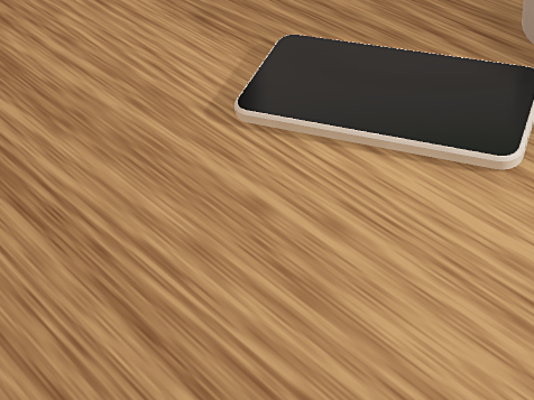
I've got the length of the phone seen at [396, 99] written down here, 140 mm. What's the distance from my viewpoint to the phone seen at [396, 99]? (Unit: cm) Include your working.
Actual span ≈ 14.0 cm (as stated)
Opposite edges: (257, 70), (533, 122)
Span in the image = √((533 - 257)² + (122 - 70)²) = 281 px
Focal length ≈ 790 px
Depth = focal length × actual span / span in the image = 790 × 14.0 / 281 = 39.4 cm
